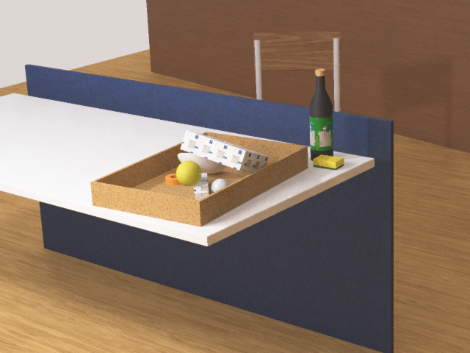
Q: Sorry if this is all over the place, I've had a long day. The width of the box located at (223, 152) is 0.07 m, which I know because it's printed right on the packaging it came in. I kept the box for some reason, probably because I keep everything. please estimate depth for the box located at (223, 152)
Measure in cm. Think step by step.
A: Actual size ≈ 7.0 cm, as given
Opposite edges: (221, 163), (227, 142)
Size in the image = √((227 - 221)² + (163 - 142)²) = 22 px
Focal length ≈ 1100 px
Distance from the camera = focal length · actual size / size in the image = 1100 · 7.0 / 22 = 350.0 cm
